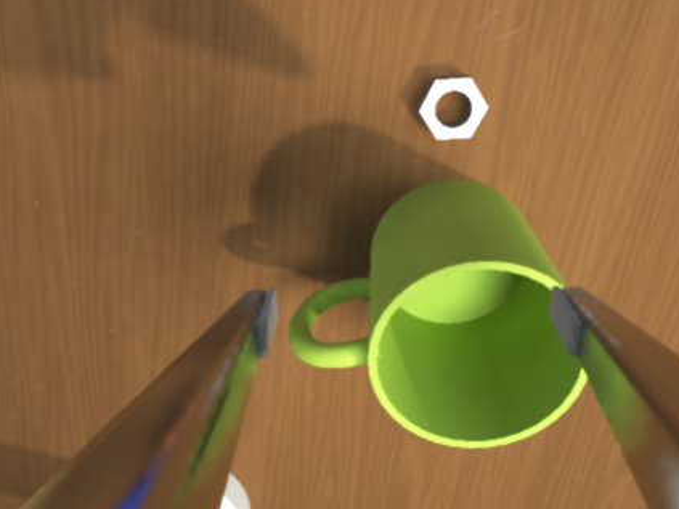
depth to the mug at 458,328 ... 0.3 meters
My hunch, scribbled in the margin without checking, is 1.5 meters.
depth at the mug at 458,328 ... 0.3 meters
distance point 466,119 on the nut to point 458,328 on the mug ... 0.11 meters
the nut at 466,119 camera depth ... 0.25 meters
